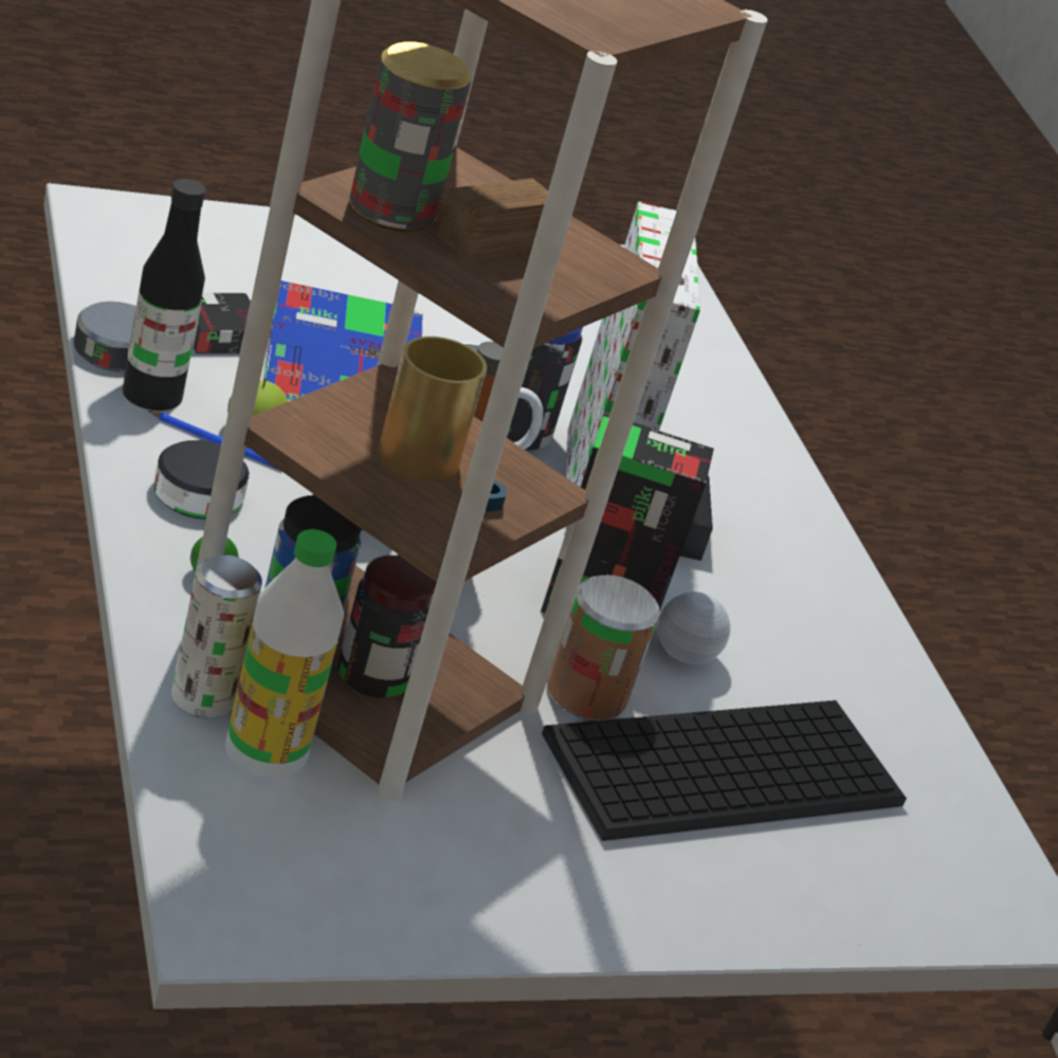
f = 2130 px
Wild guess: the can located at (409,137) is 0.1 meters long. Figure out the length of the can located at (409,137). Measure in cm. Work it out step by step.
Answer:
Distance from the camera: about 153.3 cm
Opposite edges: (386, 227), (432, 46)
Apparent size = sqrt((432 - 386)^2 + (227 - 46)^2) = 187 px
Physical size = distance from the camera * apparent size / focal length = 153.3 * 187 / 2130 = 13.5 cm
